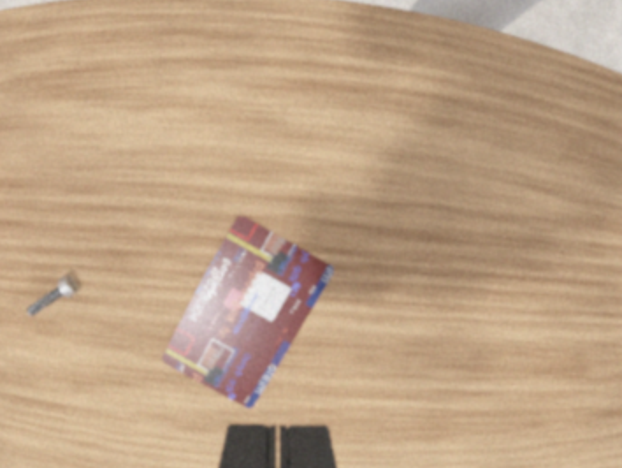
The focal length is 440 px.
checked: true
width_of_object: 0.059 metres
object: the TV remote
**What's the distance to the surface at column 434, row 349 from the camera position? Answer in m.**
Somewhere near 0.222 metres.

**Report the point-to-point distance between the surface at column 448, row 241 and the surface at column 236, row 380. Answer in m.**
Somewhere around 0.129 metres.

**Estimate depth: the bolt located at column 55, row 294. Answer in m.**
I'd estimate 0.198 metres.

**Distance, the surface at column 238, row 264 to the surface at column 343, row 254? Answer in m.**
My estimate is 0.051 metres.

